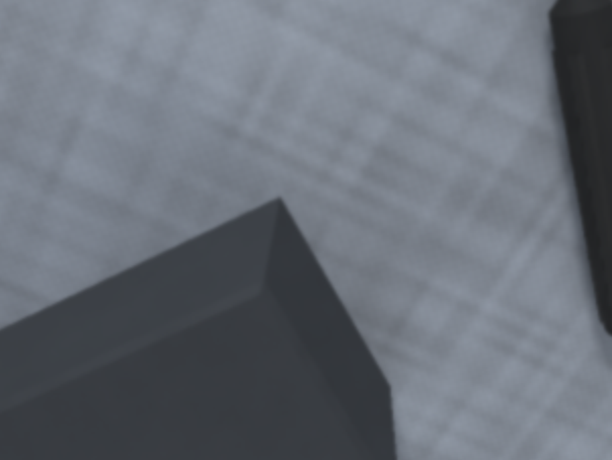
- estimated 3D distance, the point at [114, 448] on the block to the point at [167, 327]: 0.026 m
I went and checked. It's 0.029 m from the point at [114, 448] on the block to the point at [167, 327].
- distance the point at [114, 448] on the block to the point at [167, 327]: 0.029 m
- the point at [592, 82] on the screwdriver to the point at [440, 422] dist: 0.097 m
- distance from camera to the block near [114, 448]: 0.159 m
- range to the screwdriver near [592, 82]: 0.155 m
